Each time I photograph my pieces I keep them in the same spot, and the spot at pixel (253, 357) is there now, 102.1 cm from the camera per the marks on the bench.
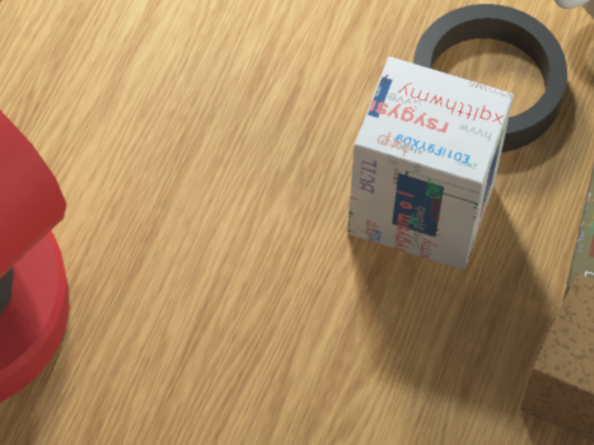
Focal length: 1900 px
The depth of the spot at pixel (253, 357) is 102.1 cm.
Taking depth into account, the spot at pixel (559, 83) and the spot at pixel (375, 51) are 11 cm apart.
